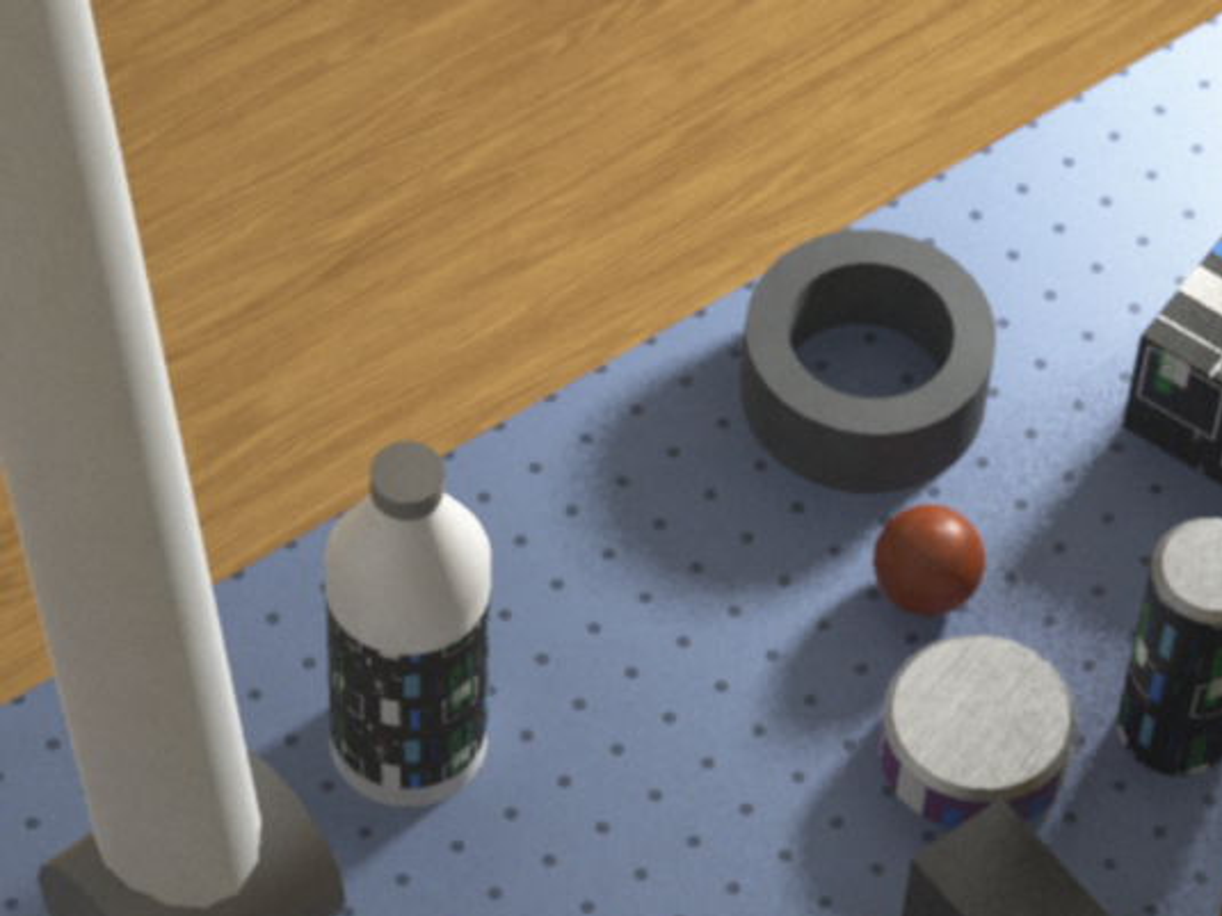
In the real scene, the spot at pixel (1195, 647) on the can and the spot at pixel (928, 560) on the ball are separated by 15 cm, point to point.
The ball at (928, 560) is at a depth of 219 cm.
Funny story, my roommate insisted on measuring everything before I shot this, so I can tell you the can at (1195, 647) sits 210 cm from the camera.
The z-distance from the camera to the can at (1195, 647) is 210 cm.
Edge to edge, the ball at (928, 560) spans 5 cm.
